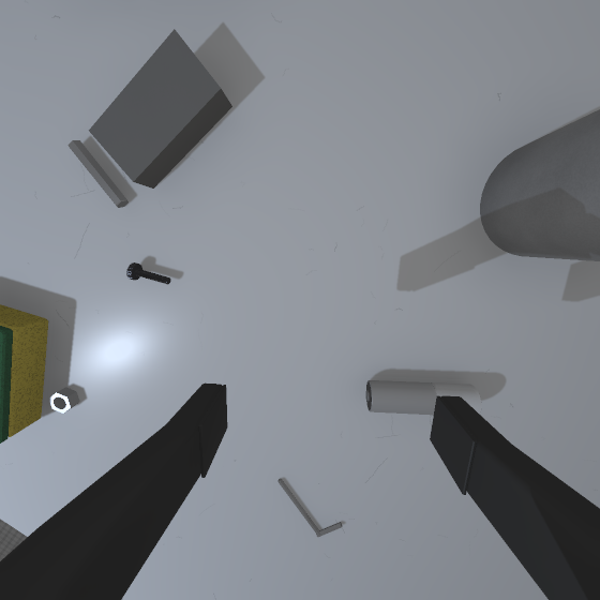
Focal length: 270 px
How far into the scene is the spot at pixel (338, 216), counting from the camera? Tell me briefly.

The spot at pixel (338, 216) has a depth from the camera of 6.8 inches.

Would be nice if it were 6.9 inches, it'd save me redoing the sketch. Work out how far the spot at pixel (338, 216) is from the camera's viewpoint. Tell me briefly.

The camera is separated from the spot at pixel (338, 216) by 6.8 inches.

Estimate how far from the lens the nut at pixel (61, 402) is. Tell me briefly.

Measured from the camera, the nut at pixel (61, 402) is 8.5 inches away.

